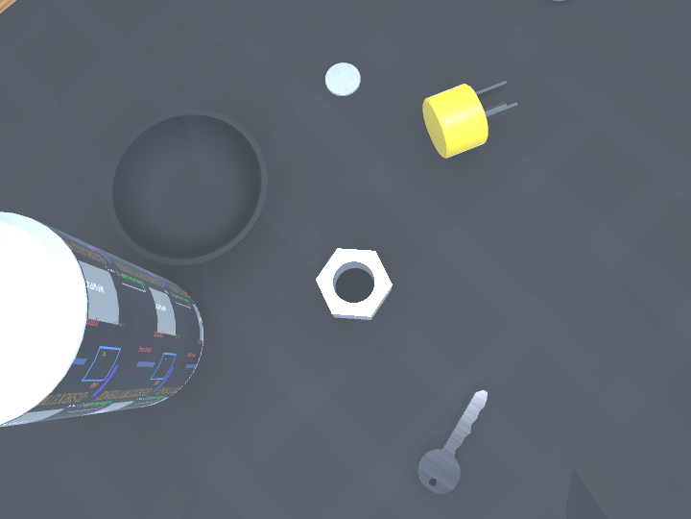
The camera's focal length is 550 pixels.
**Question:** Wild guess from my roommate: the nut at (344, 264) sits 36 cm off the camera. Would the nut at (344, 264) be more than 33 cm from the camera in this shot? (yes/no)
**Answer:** no

